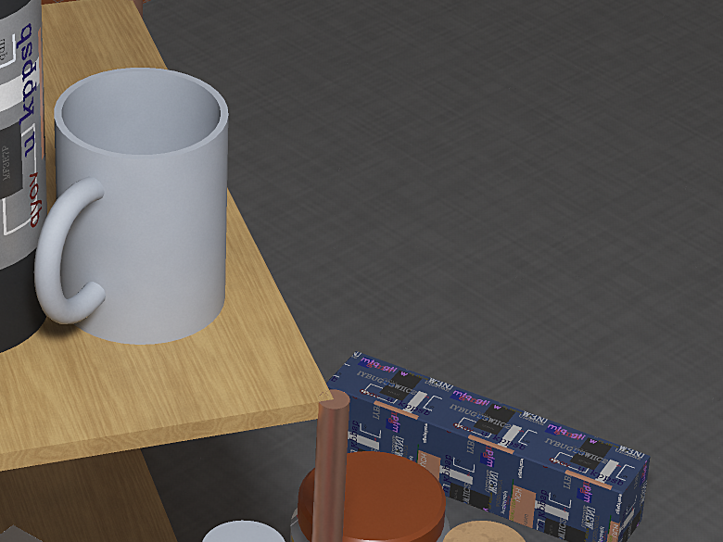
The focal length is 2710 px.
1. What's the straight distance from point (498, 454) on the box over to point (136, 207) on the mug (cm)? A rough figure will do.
About 42 cm
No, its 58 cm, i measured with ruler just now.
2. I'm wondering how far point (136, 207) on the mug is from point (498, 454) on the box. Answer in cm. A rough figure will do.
58 cm
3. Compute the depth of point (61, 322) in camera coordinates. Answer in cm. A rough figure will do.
About 146 cm
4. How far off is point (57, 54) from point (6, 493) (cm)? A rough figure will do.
About 38 cm
